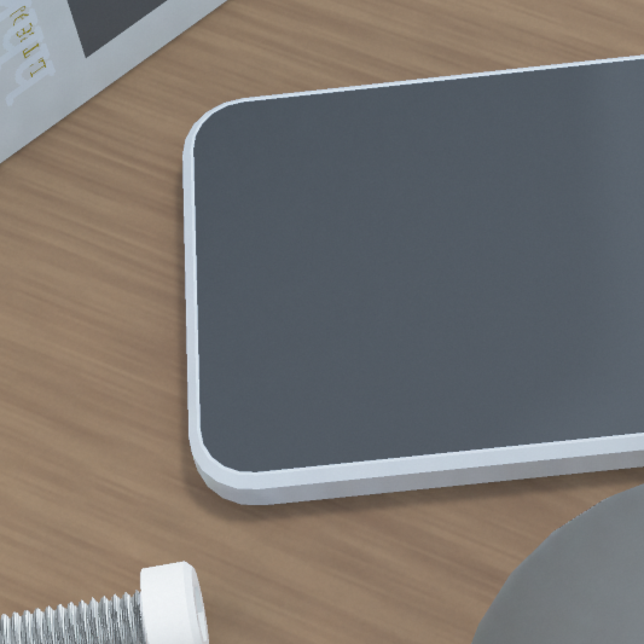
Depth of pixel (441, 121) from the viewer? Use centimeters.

44.3cm

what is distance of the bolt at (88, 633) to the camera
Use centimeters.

40cm

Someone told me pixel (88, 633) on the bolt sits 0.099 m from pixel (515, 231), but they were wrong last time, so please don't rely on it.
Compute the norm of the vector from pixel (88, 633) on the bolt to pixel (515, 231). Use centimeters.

9cm

